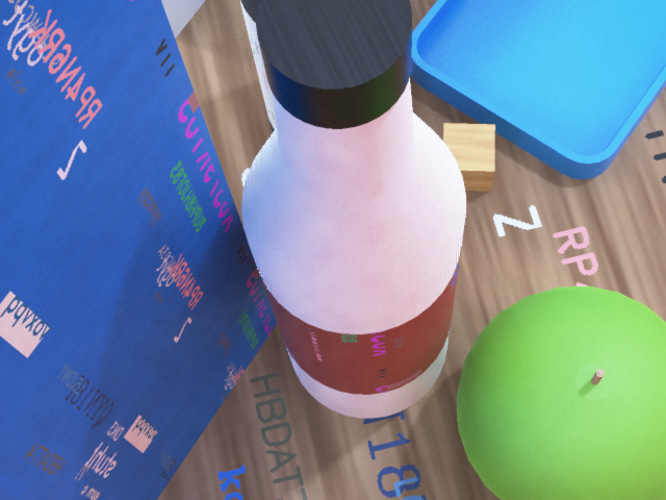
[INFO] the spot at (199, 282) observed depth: 337 millimetres.
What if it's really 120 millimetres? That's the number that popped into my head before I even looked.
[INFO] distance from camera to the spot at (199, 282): 337 millimetres.
